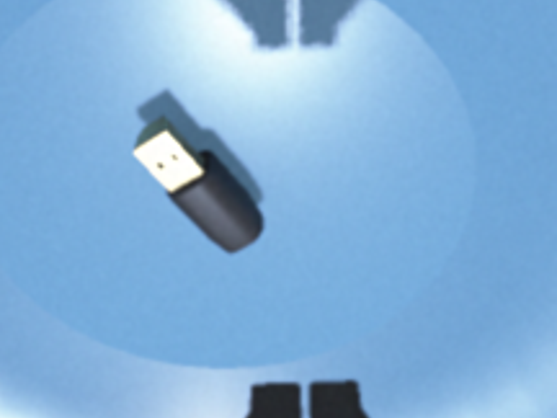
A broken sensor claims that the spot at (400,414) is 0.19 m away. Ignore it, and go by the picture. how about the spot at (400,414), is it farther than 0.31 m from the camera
Nope
